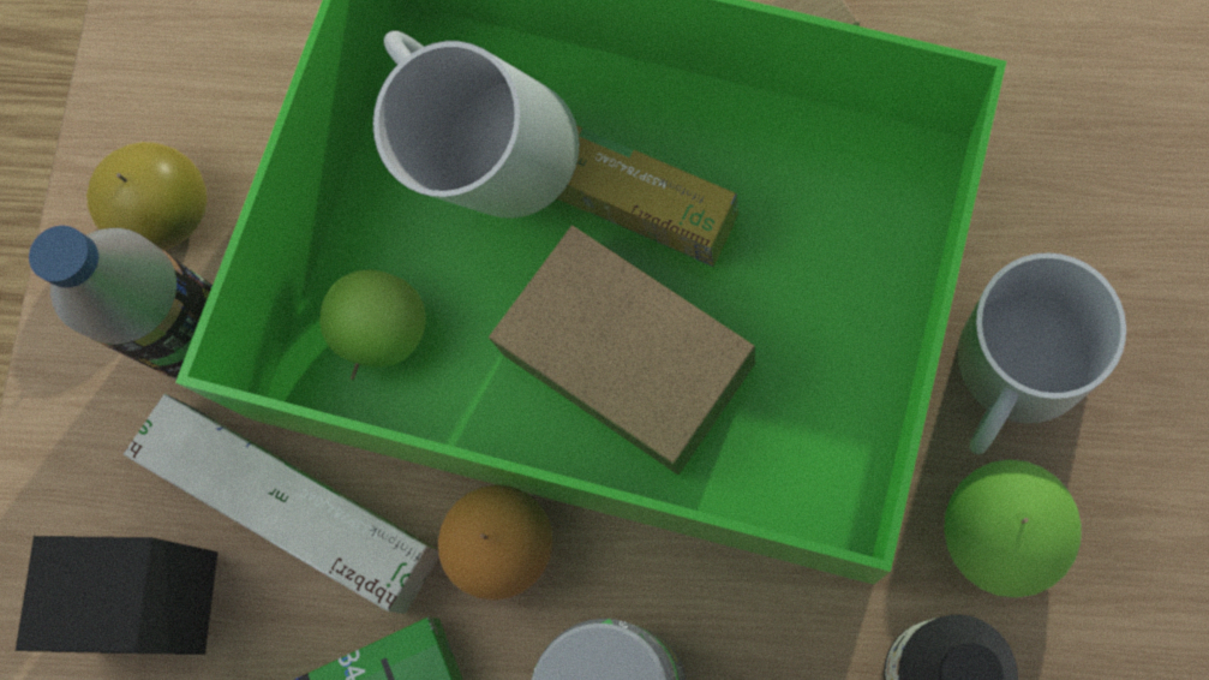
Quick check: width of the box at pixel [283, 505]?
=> Approx. 1.7 inches.
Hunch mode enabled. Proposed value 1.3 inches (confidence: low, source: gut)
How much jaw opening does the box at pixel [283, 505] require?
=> Approx. 1.7 inches.
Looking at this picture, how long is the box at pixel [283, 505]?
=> Approx. 7.6 inches.
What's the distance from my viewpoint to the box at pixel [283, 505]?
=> Approx. 32.7 inches.
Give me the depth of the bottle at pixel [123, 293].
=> Approx. 29.8 inches.
